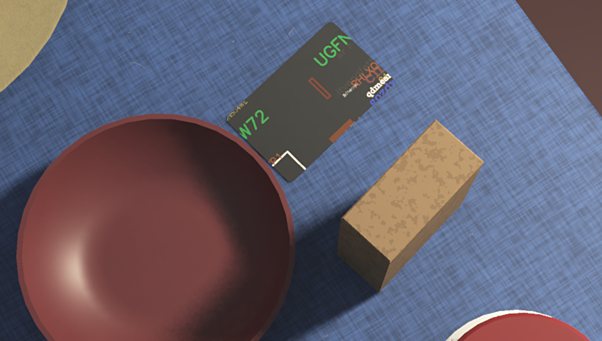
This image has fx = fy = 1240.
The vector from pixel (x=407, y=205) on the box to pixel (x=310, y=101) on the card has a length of 0.134 m.
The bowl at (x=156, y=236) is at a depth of 0.692 m.
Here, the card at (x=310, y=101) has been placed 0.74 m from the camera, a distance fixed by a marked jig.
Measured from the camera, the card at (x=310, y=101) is 0.74 m away.
